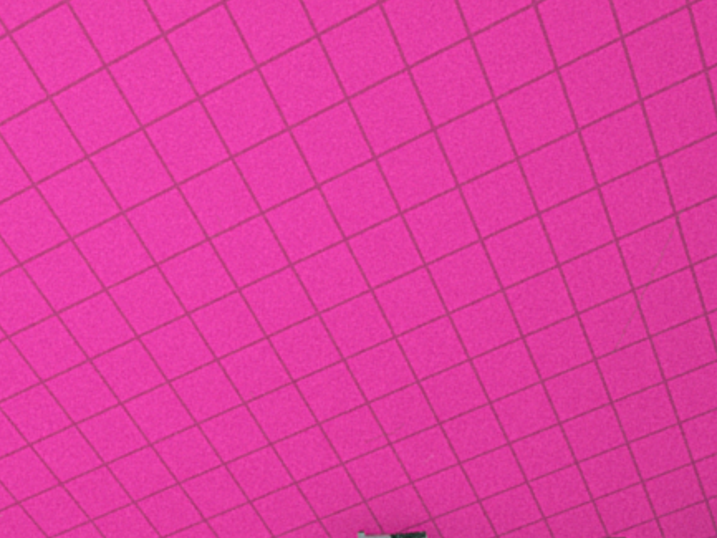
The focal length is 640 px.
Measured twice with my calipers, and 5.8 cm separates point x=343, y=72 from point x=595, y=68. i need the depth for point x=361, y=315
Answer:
About 17 cm.
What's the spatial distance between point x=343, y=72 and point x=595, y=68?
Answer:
5.8 cm.
